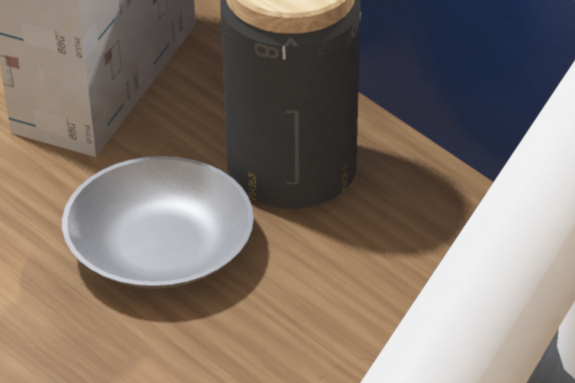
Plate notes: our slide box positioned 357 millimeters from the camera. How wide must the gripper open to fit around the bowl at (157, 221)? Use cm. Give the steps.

Depth ≈ 110.8 cm
Endpoints: (62, 222), (251, 222)
Size in the image = 251 - 62 = 189 px
Focal length ≈ 1810 px
True size = depth · size in the image / focal length = 110.8 · 189 / 1810 = 11.6 cm
